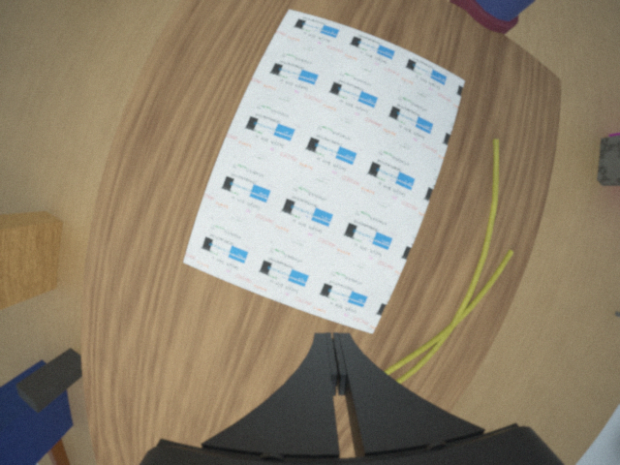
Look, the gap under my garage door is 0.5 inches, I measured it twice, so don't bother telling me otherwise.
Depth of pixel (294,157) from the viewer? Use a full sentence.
Seen from the camera, pixel (294,157) lies at a depth of 10.1 inches.
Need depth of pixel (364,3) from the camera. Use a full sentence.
The camera sees pixel (364,3) at a depth of 9.4 inches.
